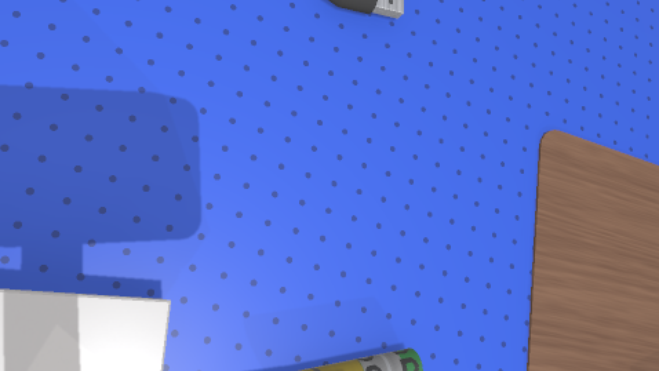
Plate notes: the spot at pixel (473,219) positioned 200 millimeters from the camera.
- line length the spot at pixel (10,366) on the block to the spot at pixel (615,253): 226 millimeters
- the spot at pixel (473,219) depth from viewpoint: 200 millimeters
